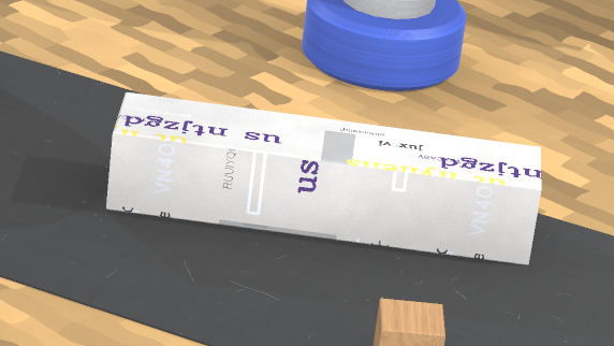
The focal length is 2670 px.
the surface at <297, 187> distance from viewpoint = 1230 mm
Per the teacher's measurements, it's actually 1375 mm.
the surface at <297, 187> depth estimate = 1375 mm
